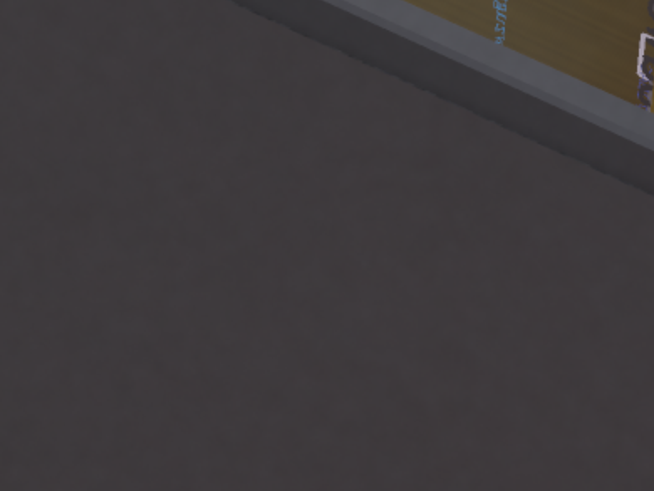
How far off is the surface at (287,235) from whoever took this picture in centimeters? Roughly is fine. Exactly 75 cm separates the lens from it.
75 cm
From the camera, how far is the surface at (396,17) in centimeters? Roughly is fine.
approximately 72 cm
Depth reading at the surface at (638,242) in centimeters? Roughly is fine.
approximately 71 cm
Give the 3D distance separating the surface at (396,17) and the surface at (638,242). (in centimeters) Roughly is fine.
approximately 4 cm
